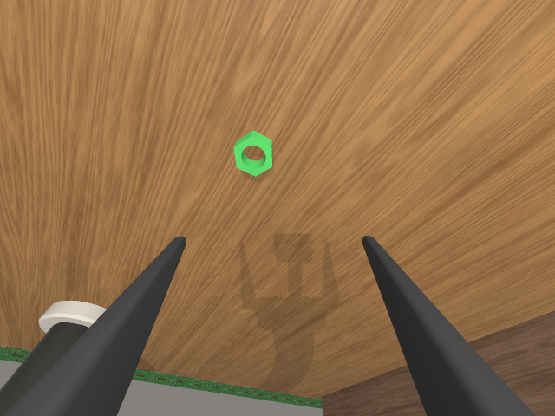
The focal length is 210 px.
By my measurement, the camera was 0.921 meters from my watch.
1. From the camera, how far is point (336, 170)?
The range from the camera to point (336, 170) is 0.167 meters.
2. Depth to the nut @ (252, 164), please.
The camera is separated from the nut @ (252, 164) by 0.157 meters.
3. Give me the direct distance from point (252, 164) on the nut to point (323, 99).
In the real scene, point (252, 164) on the nut and point (323, 99) are separated by 0.065 meters, point to point.
